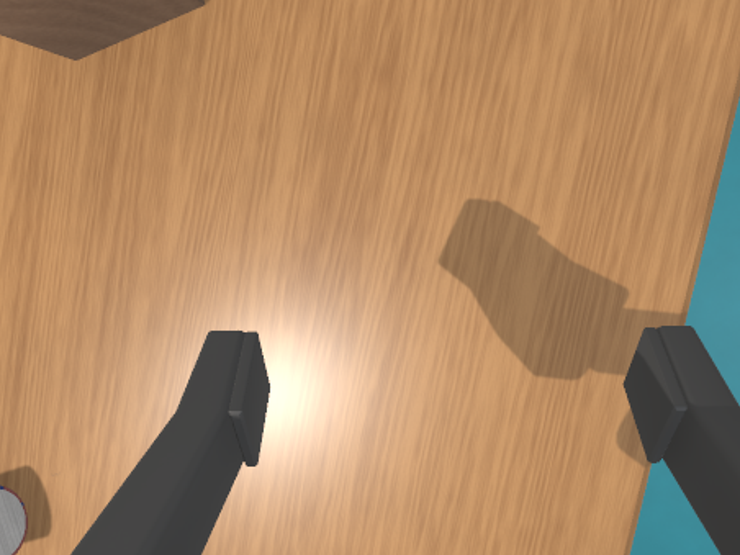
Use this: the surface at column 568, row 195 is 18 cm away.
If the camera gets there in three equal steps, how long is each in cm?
6

